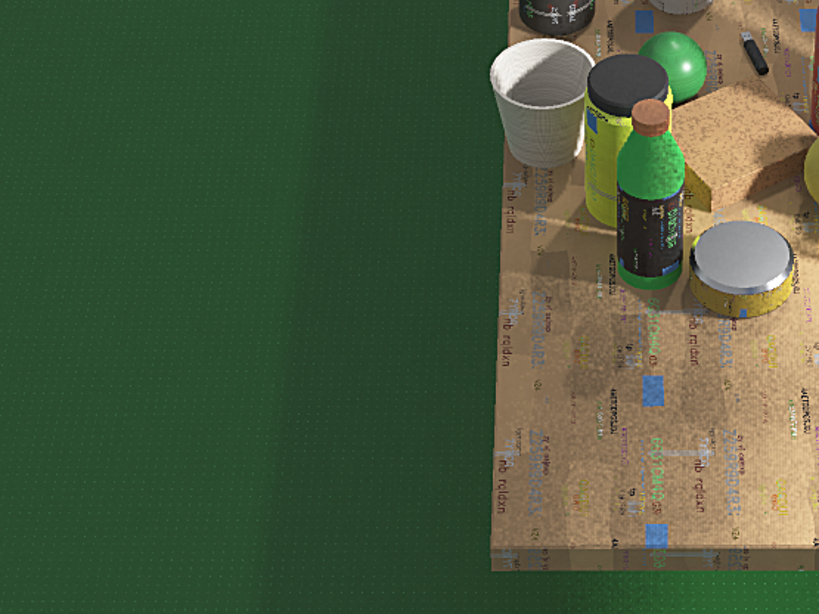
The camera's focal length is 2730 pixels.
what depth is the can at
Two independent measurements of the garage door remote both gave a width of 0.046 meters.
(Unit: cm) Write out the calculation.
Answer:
Real size ≈ 8.3 cm
Edge pixels: (689, 269), (793, 269)
Size in the image = 793 - 689 = 104 px
Depth = focal length × real size / size in the image = 2730 × 8.3 / 104 = 217.9 cm
